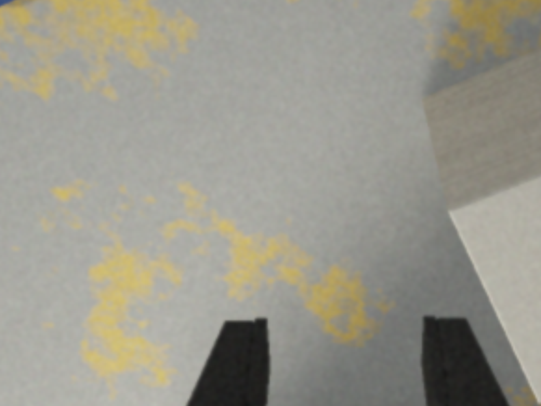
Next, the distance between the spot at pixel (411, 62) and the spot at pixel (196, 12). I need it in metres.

0.059m

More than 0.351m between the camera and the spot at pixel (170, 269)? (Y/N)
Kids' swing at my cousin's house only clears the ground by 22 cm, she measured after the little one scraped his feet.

N

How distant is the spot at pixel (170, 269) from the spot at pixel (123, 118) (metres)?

0.051m

